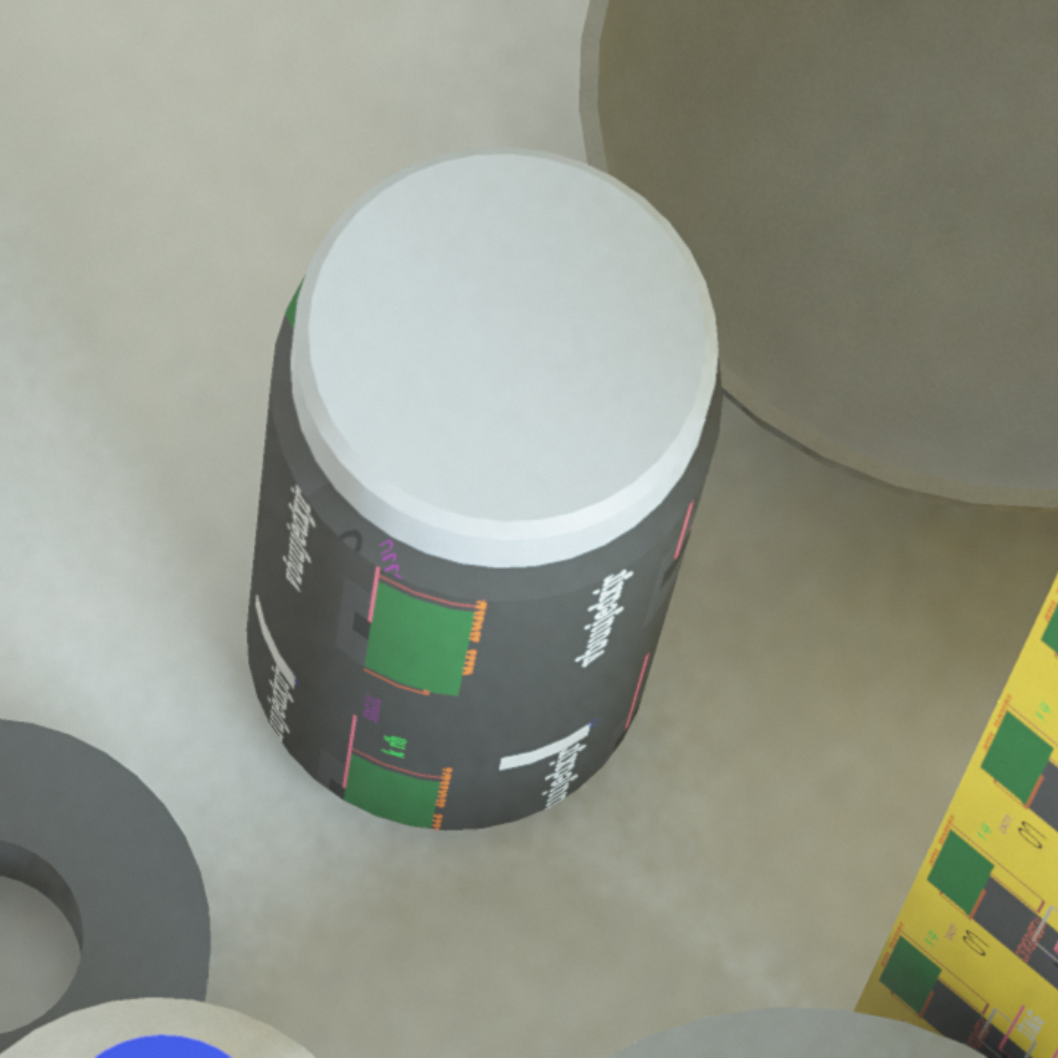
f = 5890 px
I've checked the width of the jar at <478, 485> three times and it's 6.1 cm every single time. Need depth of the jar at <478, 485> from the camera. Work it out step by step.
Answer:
Physical size = 6.1 cm (as stated)
Edge pixels: (266, 427), (685, 549)
Size in pixels = √((685 − 266)² + (549 − 427)²) = 436 px
Distance = focal length × physical size / size in pixels = 5890 × 6.1 / 436 = 82.4 cm
